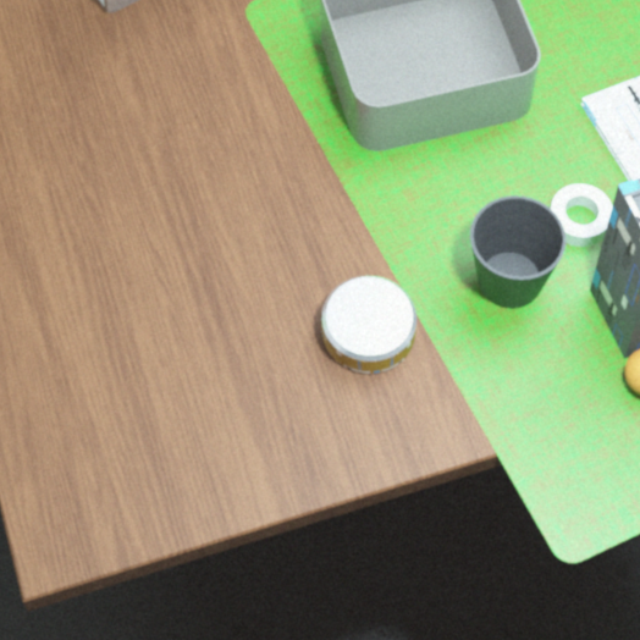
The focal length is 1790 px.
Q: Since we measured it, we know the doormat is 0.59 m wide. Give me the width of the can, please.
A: 0.08 m
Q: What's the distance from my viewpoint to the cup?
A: 1.67 m
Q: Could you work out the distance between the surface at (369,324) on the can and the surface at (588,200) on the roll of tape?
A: 0.25 m
